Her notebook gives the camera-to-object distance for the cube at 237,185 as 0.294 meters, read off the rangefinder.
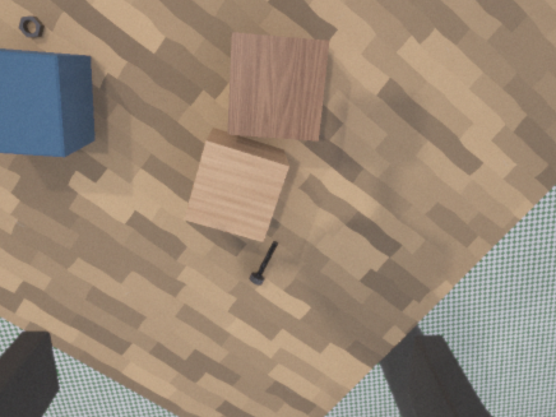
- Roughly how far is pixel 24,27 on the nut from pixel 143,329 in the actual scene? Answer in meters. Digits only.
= 0.247
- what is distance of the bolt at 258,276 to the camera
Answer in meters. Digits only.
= 0.369
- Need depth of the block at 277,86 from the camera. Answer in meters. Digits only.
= 0.288
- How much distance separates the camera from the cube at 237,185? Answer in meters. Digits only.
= 0.294
